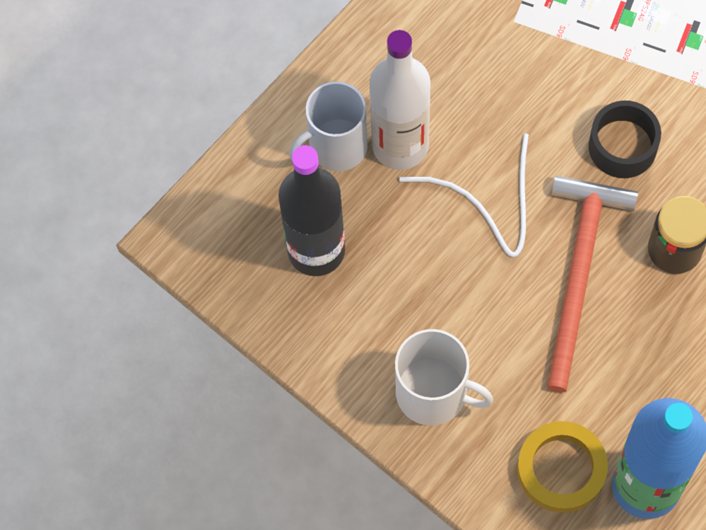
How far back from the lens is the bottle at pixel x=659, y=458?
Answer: 7.2 ft
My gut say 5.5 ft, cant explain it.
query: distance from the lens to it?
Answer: 7.2 ft
